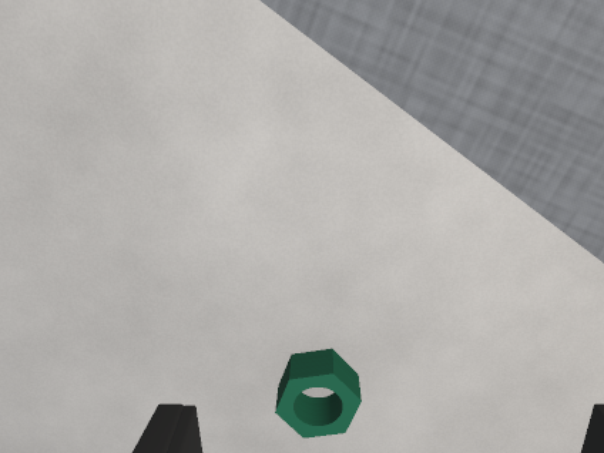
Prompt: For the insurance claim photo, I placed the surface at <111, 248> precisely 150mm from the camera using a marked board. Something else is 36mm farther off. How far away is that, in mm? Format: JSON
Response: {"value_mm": 186}

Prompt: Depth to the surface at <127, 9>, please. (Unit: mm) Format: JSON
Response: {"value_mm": 123}

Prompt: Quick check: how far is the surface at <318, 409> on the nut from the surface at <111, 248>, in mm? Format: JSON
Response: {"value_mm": 90}

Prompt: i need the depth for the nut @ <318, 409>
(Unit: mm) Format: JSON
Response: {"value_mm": 165}

